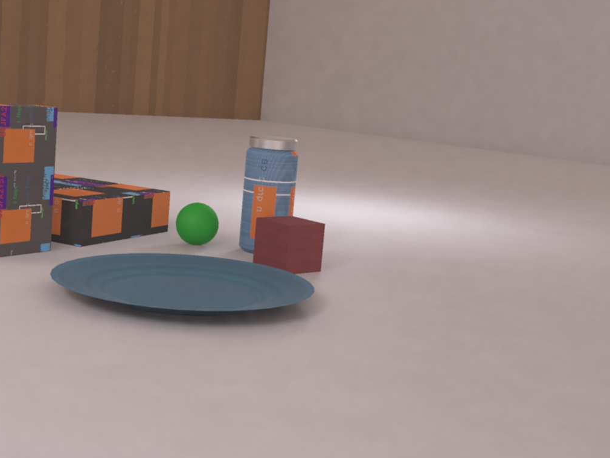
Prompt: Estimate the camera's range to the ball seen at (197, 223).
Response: 1.256 meters

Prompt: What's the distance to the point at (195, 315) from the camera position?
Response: 0.912 meters

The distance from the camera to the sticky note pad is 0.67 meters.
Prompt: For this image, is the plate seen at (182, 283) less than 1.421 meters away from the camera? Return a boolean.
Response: true

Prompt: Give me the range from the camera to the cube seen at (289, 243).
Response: 1.139 meters

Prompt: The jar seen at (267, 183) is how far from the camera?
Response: 1.239 meters

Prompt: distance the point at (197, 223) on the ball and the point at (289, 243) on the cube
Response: 0.17 meters

